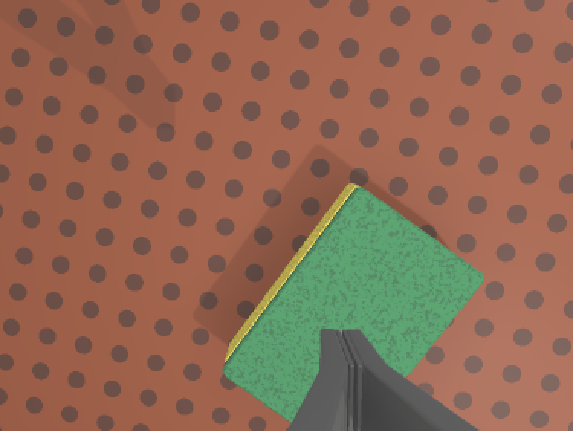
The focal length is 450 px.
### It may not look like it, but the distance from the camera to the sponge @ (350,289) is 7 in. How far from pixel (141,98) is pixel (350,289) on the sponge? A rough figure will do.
5 in.

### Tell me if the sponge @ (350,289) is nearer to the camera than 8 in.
Yes.

